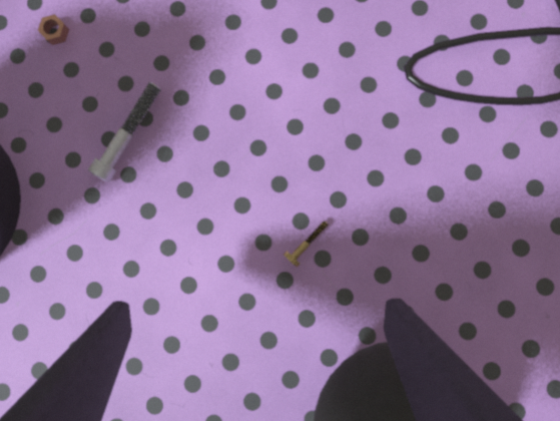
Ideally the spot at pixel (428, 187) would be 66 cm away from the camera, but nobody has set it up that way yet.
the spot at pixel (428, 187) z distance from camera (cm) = 18
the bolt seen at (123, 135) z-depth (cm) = 17.6
